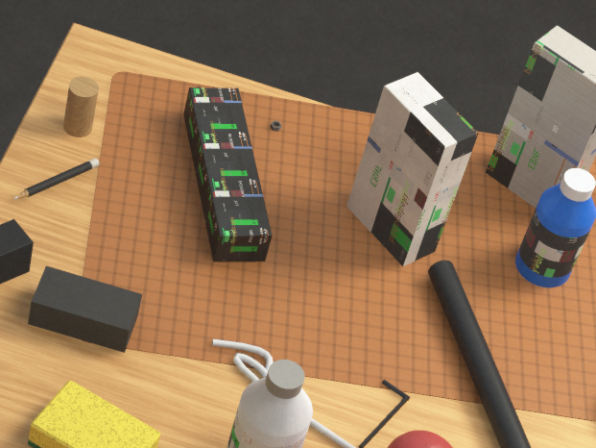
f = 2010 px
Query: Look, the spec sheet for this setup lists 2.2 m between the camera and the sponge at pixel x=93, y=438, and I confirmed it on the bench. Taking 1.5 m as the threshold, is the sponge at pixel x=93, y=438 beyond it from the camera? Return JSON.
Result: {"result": true}
